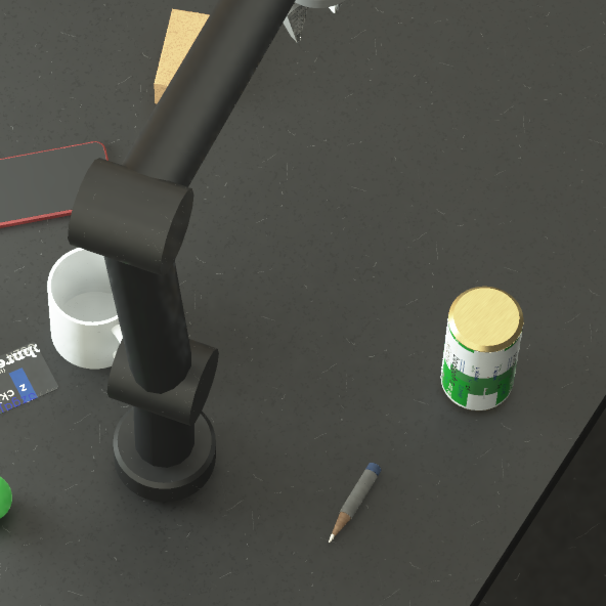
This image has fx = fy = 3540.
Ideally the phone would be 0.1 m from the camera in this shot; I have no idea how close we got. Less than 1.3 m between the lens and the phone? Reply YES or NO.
NO
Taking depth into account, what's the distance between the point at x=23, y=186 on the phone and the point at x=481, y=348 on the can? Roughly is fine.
approx. 0.5 m
